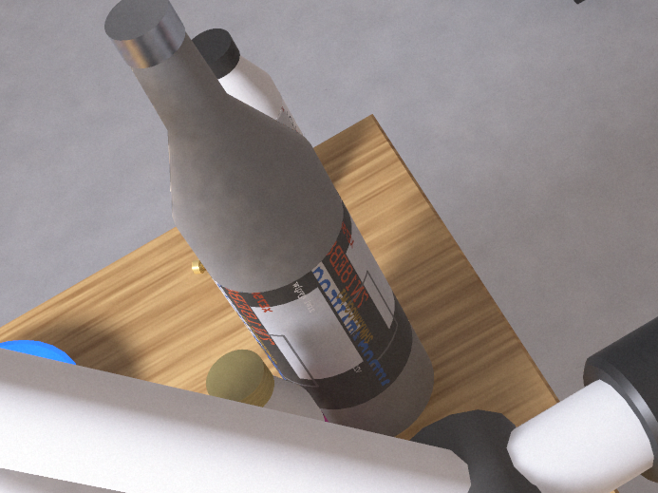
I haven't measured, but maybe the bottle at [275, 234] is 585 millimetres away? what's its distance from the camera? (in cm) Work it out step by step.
Actual span ~ 7.3 cm
Endpoints: (200, 259), (325, 171)
Span in pixels = sqrt((325 - 200)**2 + (259 - 171)**2) = 153 px
Focal length ~ 1440 px
Depth = focal length * actual span / span in pixels = 1440 * 7.3 / 153 = 68.7 cm
